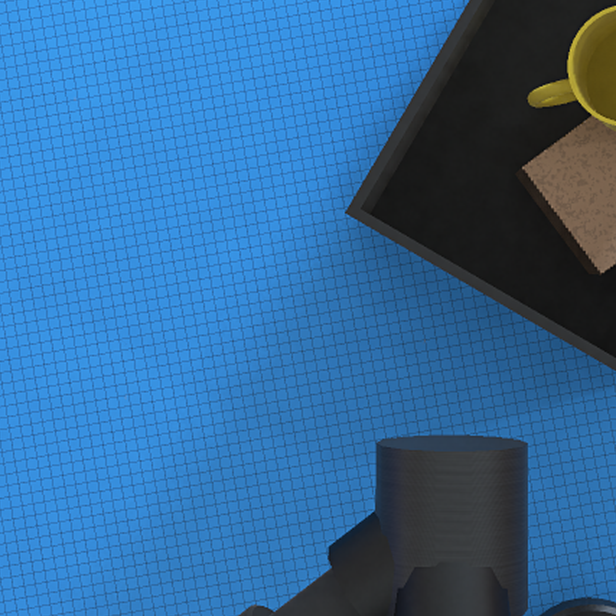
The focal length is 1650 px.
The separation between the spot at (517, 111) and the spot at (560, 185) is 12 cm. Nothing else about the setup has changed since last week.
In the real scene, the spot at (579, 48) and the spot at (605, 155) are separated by 9.9 cm, point to point.
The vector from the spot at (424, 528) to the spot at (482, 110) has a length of 43.9 cm.
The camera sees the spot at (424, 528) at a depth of 98.5 cm.
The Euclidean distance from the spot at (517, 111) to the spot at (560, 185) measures 12 cm.
